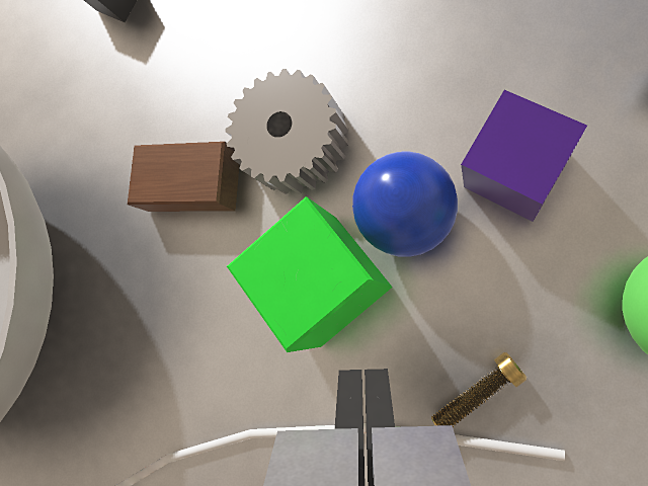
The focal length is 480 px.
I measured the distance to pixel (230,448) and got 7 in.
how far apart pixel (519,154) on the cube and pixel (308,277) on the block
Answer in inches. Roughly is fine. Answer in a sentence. From pixel (519,154) on the cube to pixel (308,277) on the block it is 3 in.
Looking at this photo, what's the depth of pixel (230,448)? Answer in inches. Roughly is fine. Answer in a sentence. The camera sees pixel (230,448) at a depth of 7 in.
